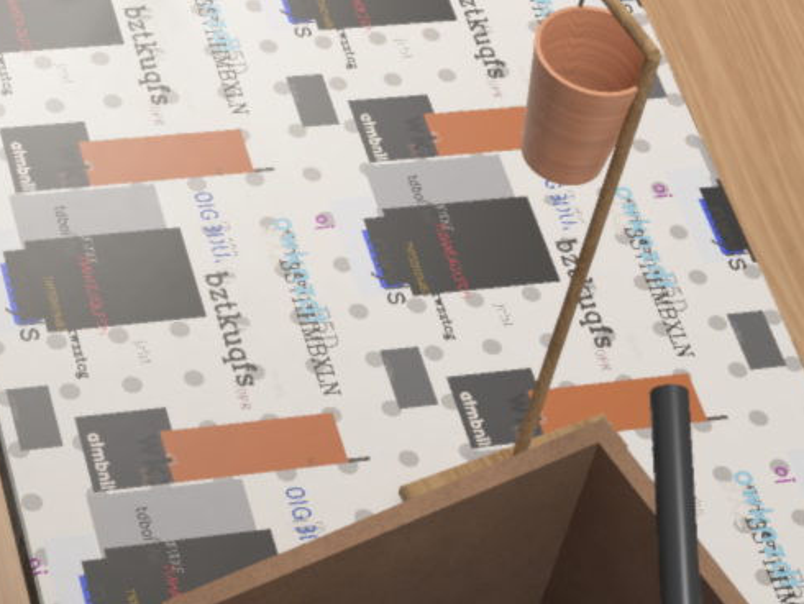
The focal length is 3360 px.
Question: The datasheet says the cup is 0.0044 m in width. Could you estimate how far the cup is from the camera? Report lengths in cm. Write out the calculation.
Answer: 0.0044 m can't be right, so I'll go by the picture.
True size ≈ 6.0 cm
Edges: (529, 89), (630, 102)
Size in pixels = √((630 − 529)² + (102 − 89)²) = 102 px
Distance from the camera = focal length × true size / size in pixels = 3360 × 6.0 / 102 = 197.6 cm
